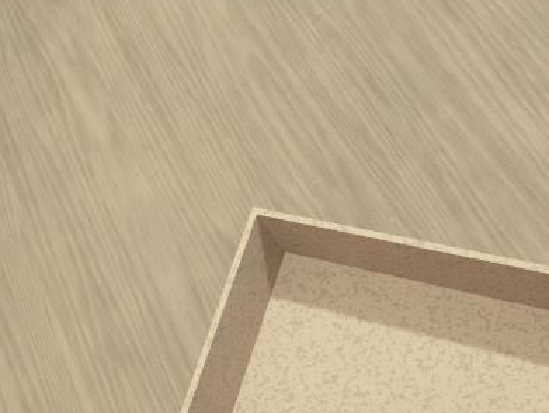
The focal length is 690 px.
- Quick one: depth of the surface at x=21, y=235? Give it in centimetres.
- 30.4 centimetres
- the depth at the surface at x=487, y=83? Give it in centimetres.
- 27 centimetres
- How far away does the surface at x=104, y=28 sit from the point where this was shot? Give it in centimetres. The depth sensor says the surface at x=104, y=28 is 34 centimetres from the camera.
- 34 centimetres
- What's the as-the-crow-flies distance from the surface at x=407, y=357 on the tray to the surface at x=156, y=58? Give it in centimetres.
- 18 centimetres
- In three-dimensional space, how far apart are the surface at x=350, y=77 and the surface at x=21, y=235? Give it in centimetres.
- 15.7 centimetres
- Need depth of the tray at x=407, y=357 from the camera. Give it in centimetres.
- 23.2 centimetres
